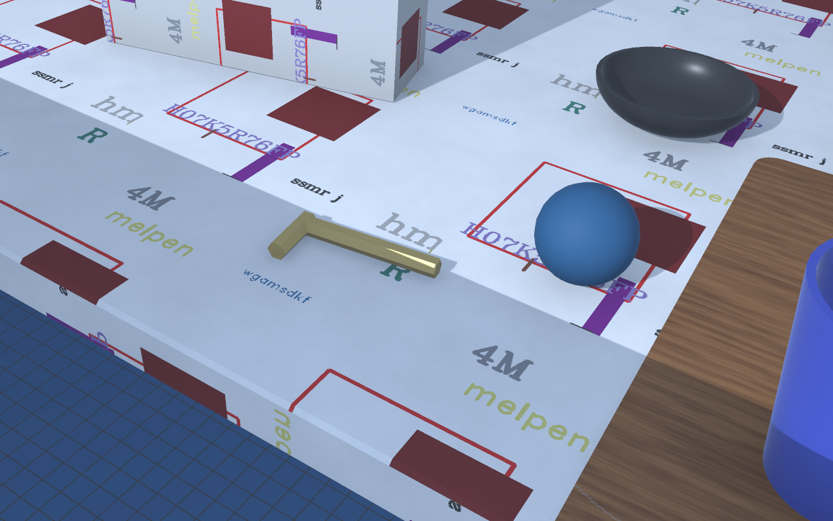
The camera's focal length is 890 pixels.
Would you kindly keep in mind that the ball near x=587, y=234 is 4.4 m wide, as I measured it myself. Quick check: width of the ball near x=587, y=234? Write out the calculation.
4.4 m can't be right, so I'll go by the picture.
Depth: about 37.9 cm
Edge pixels: (550, 271), (624, 197)
Span in pixels = sqrt((624 - 550)^2 + (271 - 197)^2) = 105 px
Real span = depth * span in pixels / focal length = 37.9 * 105 / 890 = 4.5 cm
